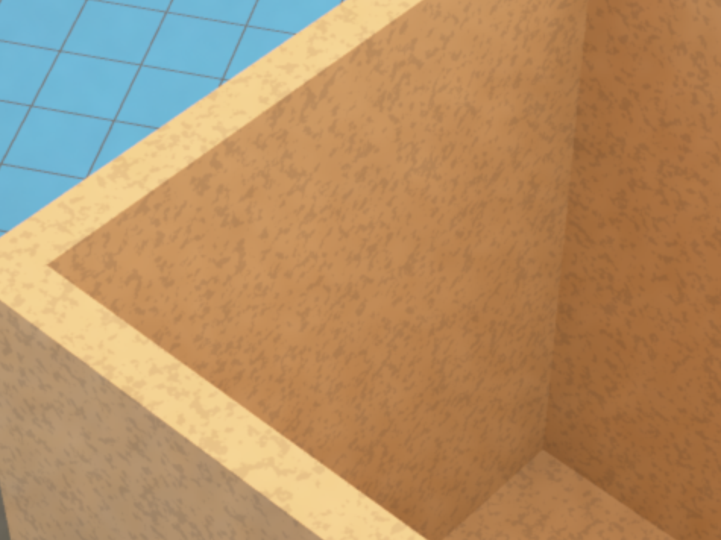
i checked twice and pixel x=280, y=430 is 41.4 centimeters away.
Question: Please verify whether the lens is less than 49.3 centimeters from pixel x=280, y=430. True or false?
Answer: true

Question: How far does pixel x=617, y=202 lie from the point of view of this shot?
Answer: 44.8 centimeters

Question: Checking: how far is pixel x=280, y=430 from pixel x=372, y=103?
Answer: 7 centimeters

